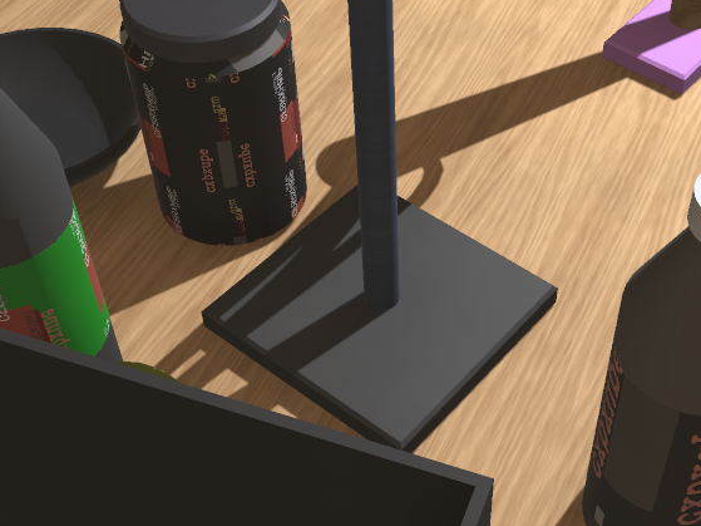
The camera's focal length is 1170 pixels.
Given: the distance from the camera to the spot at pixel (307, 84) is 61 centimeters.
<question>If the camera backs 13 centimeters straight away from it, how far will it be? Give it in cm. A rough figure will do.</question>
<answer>74 centimeters.</answer>
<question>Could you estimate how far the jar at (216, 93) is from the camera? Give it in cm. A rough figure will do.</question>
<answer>Approximately 46 centimeters.</answer>
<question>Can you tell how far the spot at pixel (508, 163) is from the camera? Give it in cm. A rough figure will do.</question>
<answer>Approximately 56 centimeters.</answer>
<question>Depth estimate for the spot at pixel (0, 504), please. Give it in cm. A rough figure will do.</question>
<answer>Approximately 40 centimeters.</answer>
